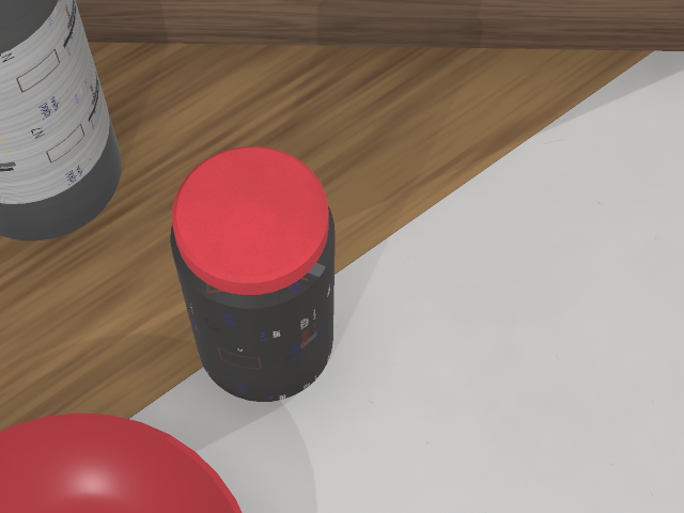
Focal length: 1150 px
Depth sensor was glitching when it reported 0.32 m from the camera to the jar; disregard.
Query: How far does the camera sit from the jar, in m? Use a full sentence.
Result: Along the camera's viewing axis, the jar is 0.45 m out.
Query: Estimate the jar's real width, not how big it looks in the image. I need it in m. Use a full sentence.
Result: In reality, the jar is 0.07 m wide.
